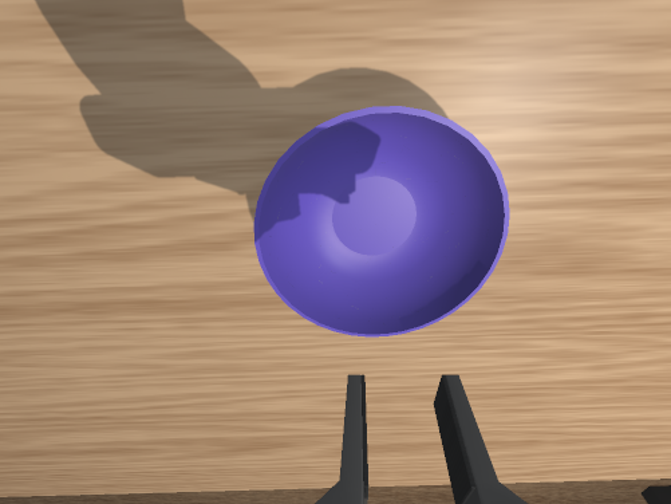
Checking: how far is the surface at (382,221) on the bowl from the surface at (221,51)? About 5.8 inches apart.
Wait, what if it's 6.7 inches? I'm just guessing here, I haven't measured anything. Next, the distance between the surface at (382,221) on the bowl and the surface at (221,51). I get 5.8 inches.
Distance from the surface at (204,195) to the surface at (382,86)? roughly 5.8 inches
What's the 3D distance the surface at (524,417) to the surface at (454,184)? Roughly 14.3 inches.
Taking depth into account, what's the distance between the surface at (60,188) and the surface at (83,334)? Somewhere around 6.3 inches.
